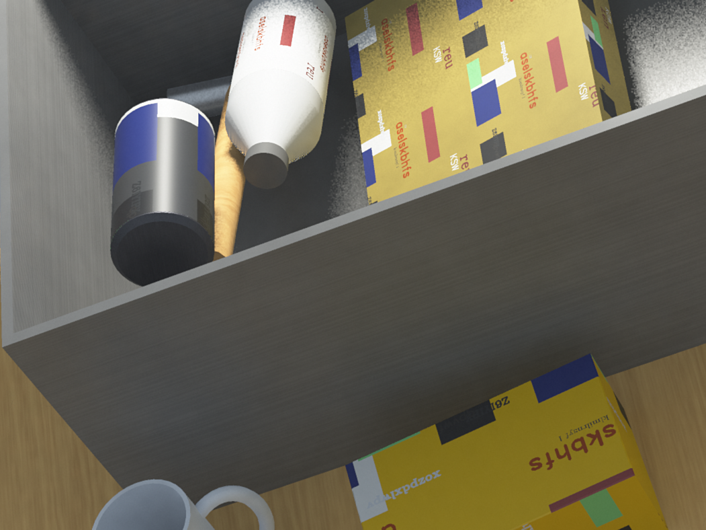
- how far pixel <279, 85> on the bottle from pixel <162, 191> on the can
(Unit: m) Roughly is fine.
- It comes to 0.2 meters.
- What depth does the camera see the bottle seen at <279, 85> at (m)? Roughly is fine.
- 2.1 meters, roughly.
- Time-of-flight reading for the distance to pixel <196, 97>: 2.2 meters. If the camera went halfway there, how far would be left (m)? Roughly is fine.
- It works out to 1.1 meters.
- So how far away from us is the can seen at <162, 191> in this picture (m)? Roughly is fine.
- 1.9 meters.
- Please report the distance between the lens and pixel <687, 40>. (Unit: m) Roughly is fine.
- 2.1 meters.
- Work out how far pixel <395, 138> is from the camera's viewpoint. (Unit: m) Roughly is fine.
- Depth: 2.1 meters.
